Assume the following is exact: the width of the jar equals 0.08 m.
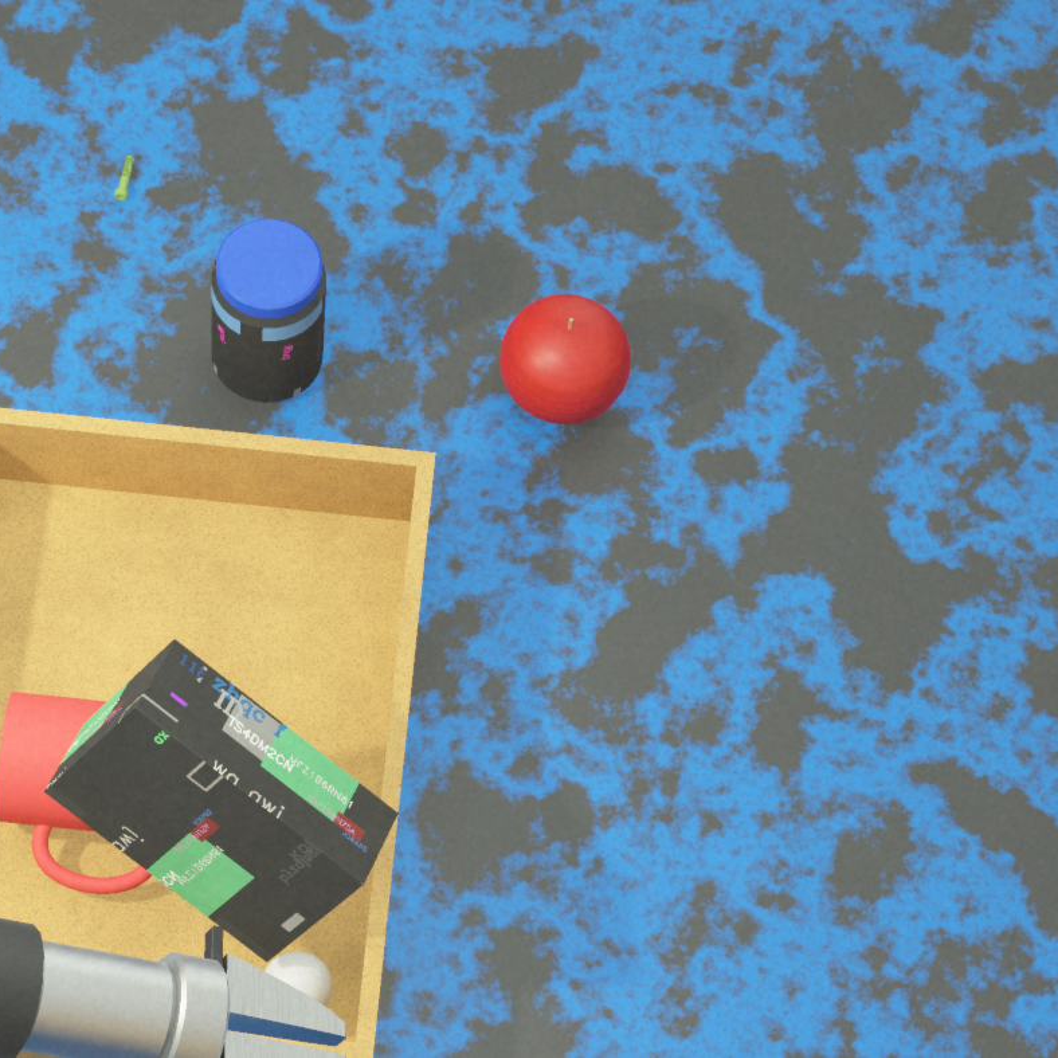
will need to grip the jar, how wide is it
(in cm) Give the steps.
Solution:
Real size = 8.0 cm (your figure)
There's nothing to calculate: the width is 8.0 cm.
